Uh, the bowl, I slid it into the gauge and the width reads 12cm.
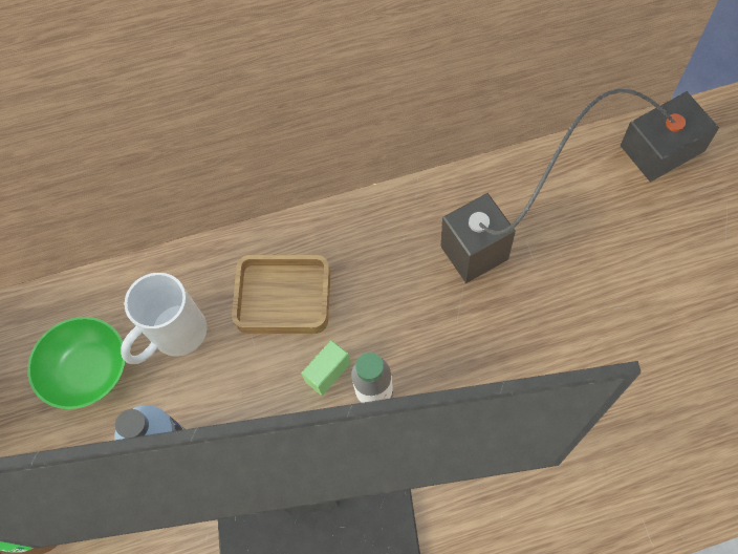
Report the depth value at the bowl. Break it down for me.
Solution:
Actual size = 12.0 cm (your figure)
Edges: (28, 363), (124, 363)
Apparent size = 124 − 28 = 96 px
Focal length ≈ 790 px
Distance from the camera = focal length × actual size / apparent size = 790 × 12.0 / 96 = 98.8 cm
